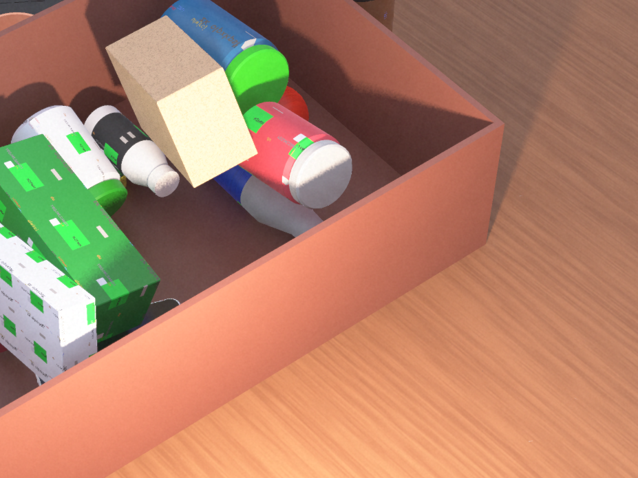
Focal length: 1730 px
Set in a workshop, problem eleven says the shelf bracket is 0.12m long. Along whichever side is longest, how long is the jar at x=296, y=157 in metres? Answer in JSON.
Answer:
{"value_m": 0.11}
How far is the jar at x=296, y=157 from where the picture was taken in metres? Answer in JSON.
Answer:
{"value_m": 1.62}
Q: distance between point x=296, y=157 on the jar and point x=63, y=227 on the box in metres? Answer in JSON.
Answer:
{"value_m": 0.23}
